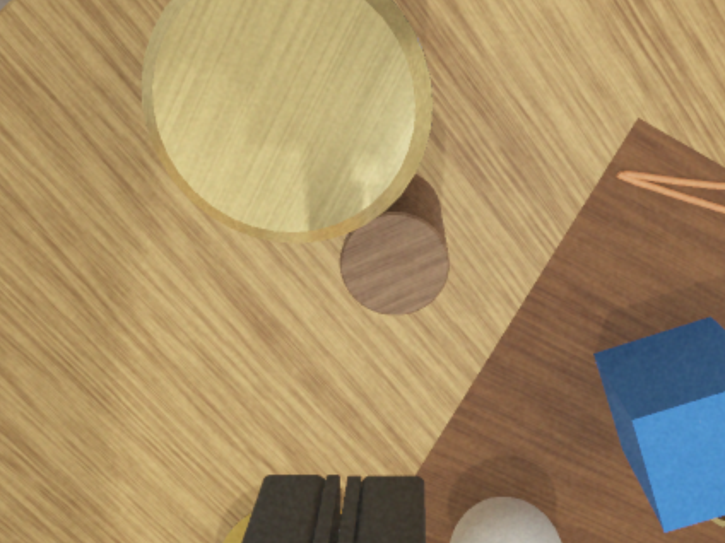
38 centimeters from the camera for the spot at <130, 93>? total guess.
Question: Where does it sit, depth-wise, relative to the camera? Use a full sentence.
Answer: Seen from the camera, the spot at <130, 93> lies at a depth of 26.9 centimeters.

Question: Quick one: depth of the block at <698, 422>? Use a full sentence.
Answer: Seen from the camera, the block at <698, 422> lies at a depth of 23.9 centimeters.

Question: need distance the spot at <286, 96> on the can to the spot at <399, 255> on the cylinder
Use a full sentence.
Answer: Taking depth into account, the spot at <286, 96> on the can and the spot at <399, 255> on the cylinder are 7.8 centimeters apart.

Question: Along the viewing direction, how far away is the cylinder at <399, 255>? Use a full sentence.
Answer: The z-distance from the camera to the cylinder at <399, 255> is 20.9 centimeters.

